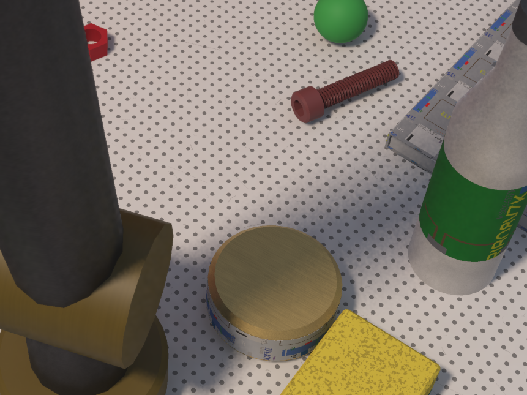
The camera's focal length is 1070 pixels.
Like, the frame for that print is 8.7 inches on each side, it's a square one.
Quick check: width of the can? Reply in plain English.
The can: about 3.3 inches.

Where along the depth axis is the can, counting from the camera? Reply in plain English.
26.1 inches, roughly.

